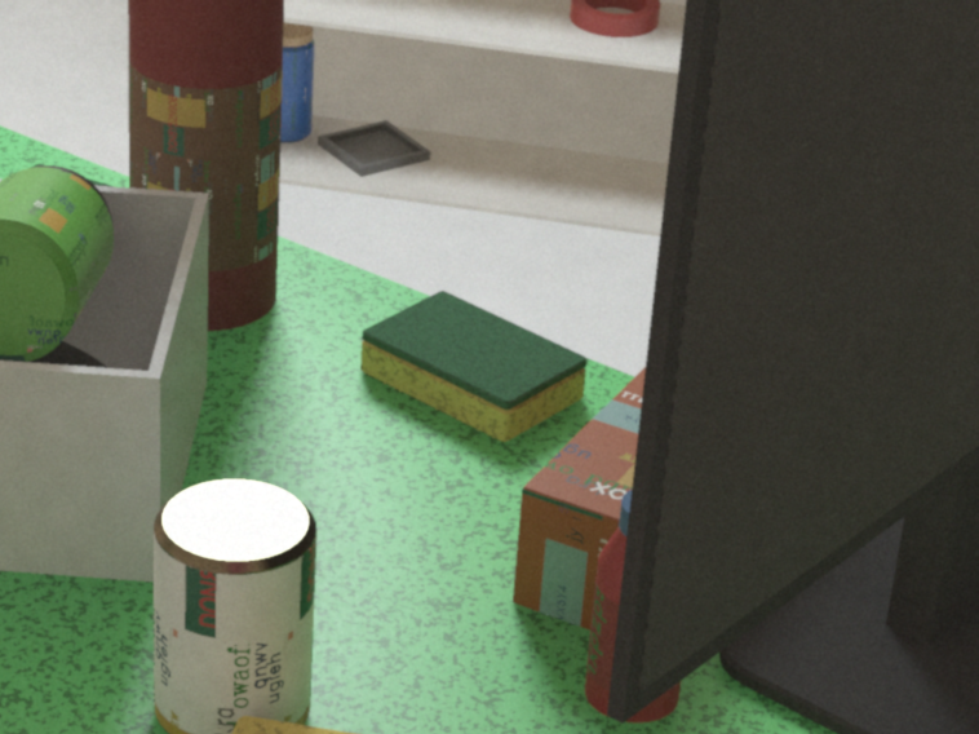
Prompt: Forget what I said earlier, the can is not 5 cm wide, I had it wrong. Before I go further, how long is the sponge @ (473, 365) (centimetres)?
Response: 12

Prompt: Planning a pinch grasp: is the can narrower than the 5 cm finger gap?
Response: No

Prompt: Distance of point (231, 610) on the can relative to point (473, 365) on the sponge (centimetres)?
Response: 35

